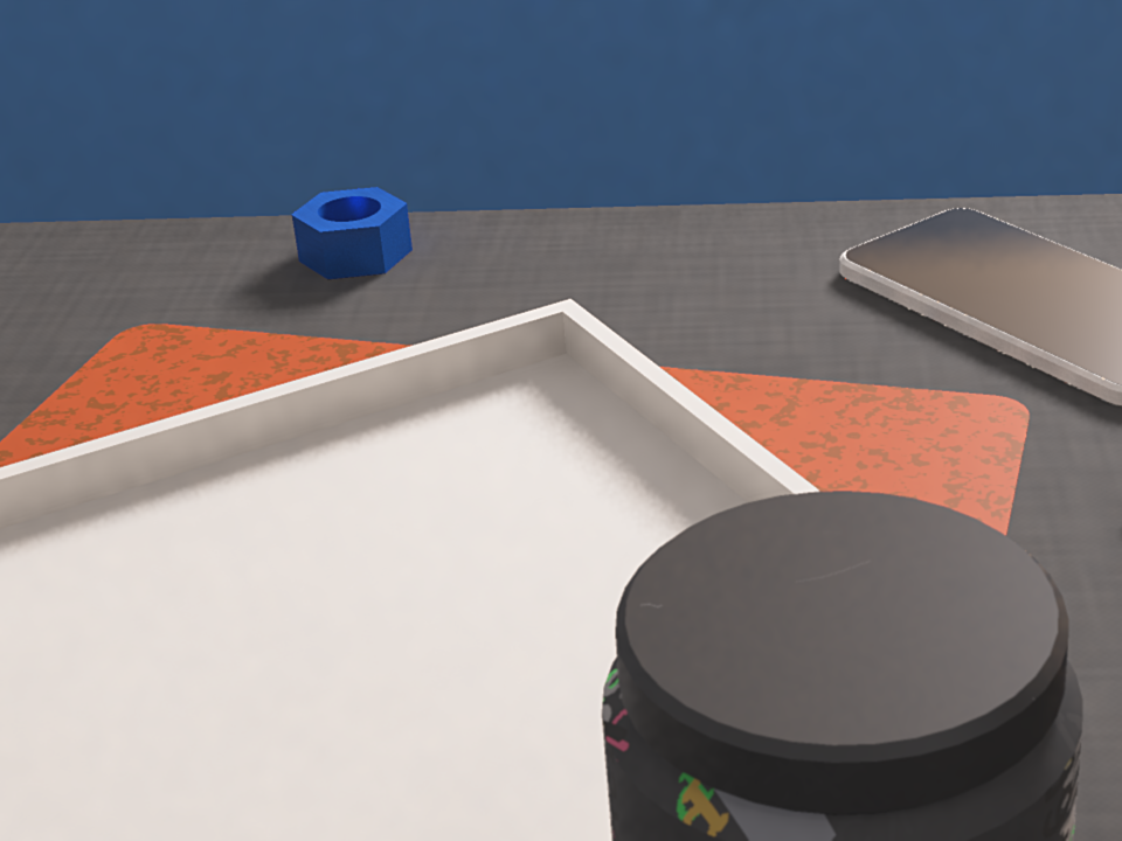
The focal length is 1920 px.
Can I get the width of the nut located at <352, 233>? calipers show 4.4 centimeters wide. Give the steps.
Actual size ≈ 4.4 cm (your figure)
Answer: 4.4 cm
